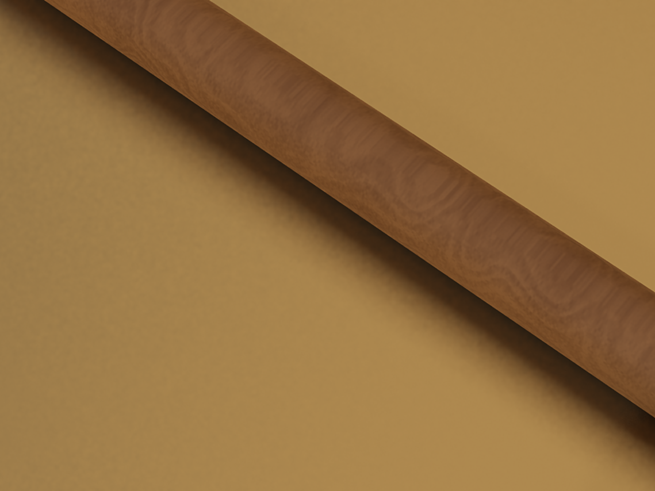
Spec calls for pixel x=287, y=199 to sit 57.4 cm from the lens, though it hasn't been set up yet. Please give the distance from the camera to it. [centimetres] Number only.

45.2

